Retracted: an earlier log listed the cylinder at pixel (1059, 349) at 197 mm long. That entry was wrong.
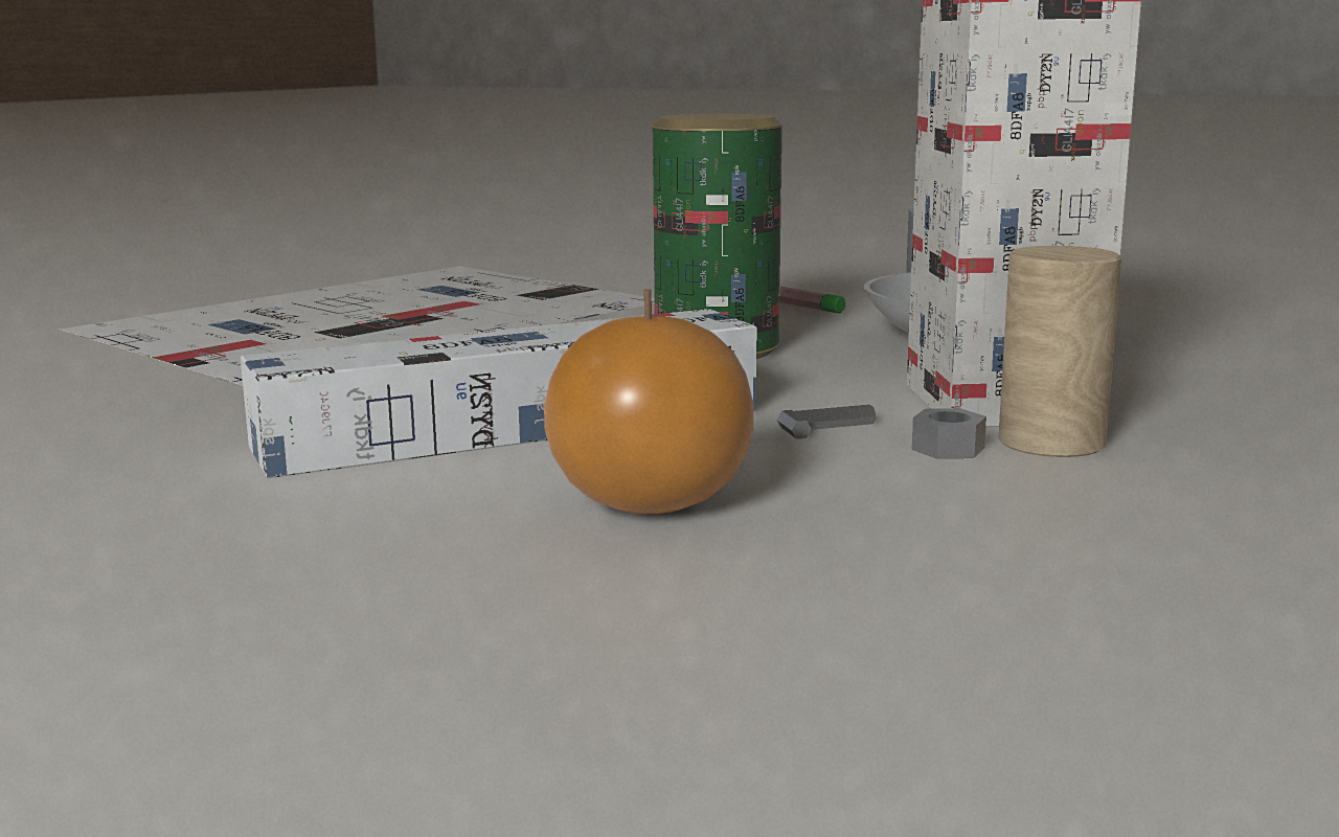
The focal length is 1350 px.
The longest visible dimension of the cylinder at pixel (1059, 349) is 82 mm.
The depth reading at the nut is 530 mm.
